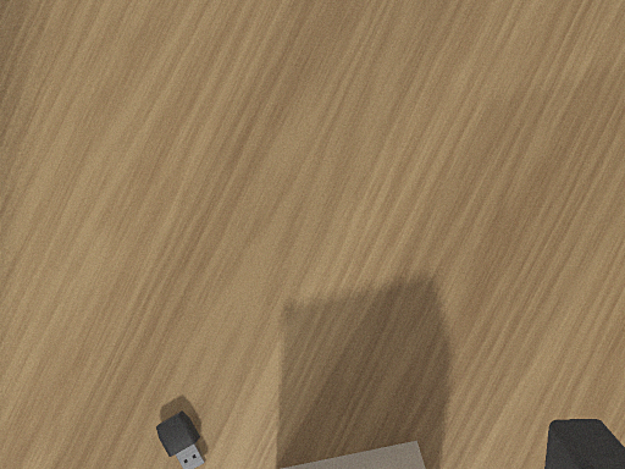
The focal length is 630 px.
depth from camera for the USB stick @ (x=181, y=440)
about 338 millimeters
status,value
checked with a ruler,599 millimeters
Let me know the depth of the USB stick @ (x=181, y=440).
599 millimeters
